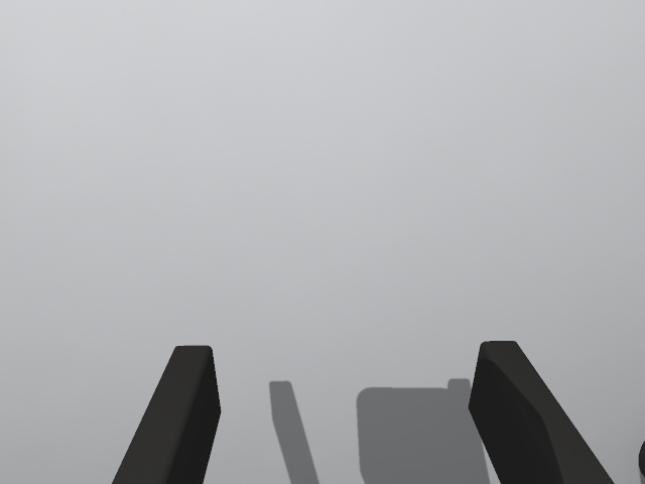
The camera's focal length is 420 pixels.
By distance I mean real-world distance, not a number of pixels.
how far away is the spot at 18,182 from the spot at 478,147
Close to 16.2 cm.

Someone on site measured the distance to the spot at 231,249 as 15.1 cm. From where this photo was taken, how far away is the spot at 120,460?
The camera is 20 cm from the spot at 120,460.

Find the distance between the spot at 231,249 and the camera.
Using the given value, 15.1 cm.

